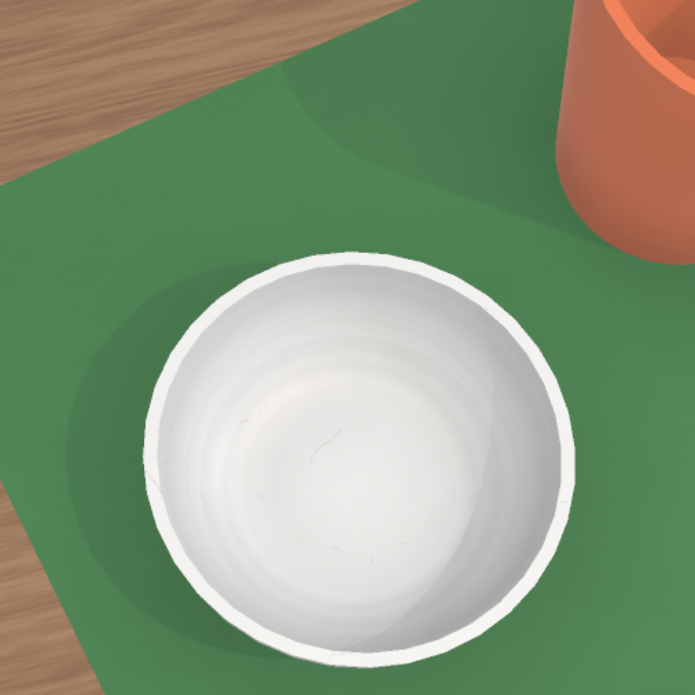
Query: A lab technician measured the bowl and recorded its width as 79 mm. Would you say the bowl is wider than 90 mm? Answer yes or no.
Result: No.
